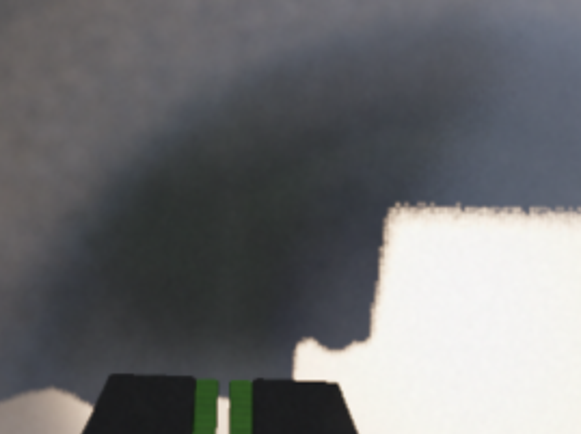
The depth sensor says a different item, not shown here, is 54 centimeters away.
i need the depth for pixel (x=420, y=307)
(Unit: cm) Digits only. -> 12.5
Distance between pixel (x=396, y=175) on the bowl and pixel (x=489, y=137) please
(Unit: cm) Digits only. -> 1.1
